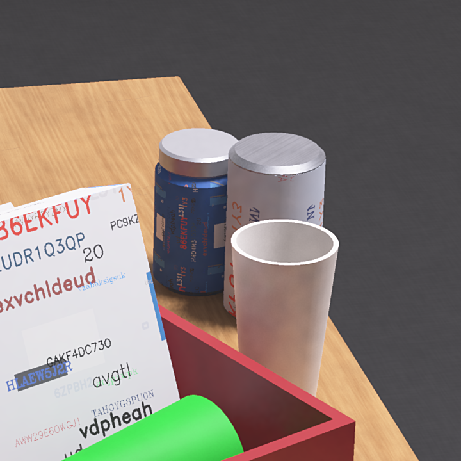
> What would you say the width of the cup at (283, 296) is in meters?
around 0.06 metres
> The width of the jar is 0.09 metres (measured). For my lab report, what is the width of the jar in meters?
0.09 metres
